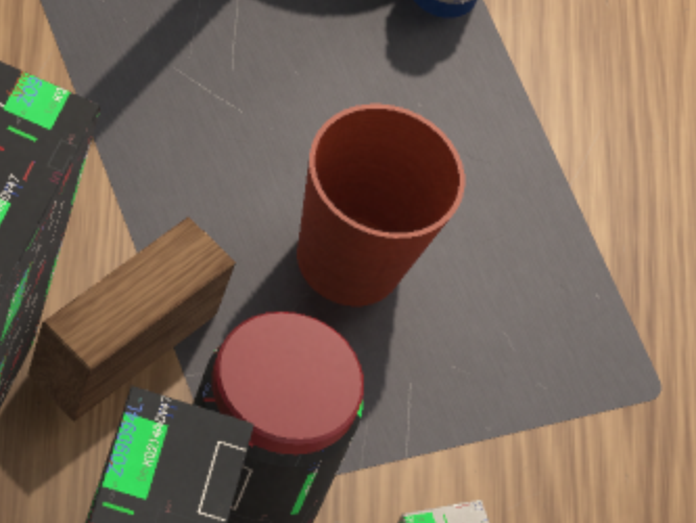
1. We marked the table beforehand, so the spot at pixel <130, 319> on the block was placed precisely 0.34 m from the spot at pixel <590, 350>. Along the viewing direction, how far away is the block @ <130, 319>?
2.07 m
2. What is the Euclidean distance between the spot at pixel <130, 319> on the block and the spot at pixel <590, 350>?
0.34 m
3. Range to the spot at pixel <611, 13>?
2.39 m
